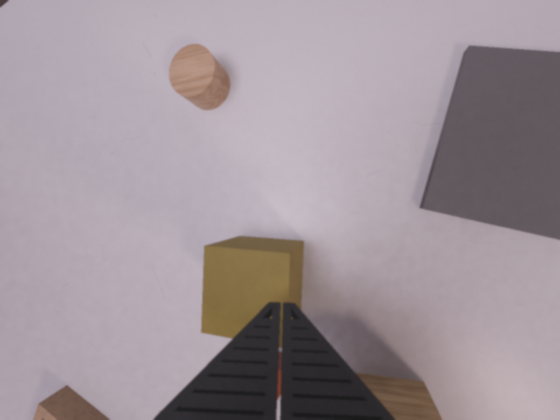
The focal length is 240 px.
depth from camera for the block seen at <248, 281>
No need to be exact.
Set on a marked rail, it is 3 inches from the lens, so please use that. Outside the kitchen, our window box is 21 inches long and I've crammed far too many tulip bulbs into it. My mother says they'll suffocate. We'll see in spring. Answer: 3 inches
